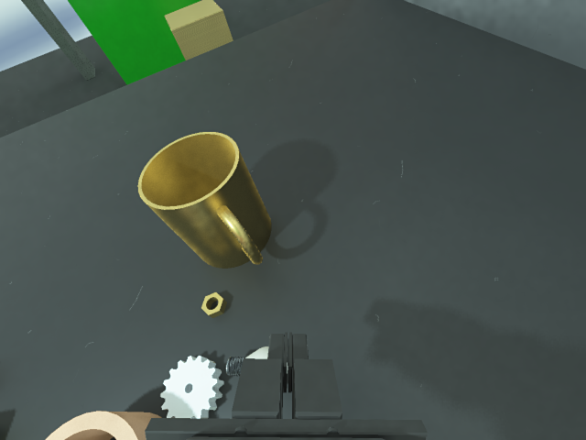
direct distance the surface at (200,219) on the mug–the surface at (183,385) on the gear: 13 centimetres
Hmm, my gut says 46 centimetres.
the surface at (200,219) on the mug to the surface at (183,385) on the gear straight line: 13 centimetres
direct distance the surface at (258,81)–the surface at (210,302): 41 centimetres
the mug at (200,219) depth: 23 centimetres
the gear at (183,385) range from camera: 23 centimetres
